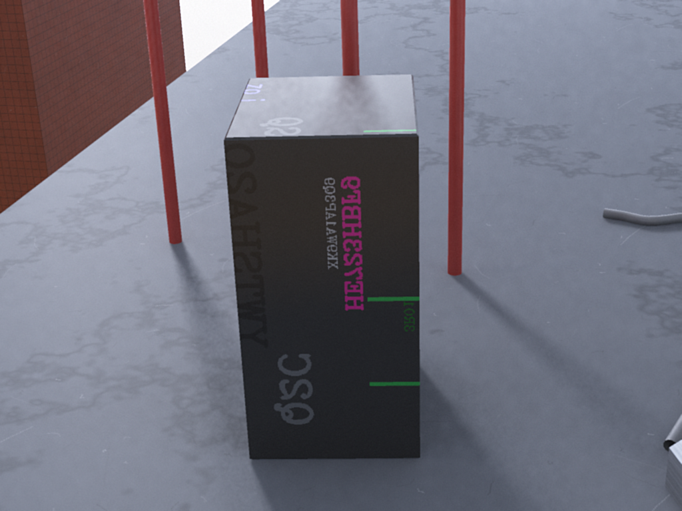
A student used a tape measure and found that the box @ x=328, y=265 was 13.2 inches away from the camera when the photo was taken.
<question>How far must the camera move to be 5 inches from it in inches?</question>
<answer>That comes to 8.2 inches.</answer>
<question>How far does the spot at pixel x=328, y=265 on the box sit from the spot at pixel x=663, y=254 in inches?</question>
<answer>Straight line: 9 inches.</answer>
